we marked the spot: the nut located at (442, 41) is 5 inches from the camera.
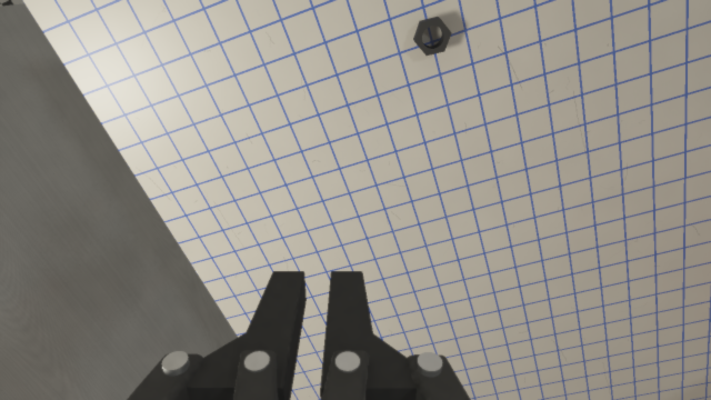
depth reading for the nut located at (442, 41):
5 inches
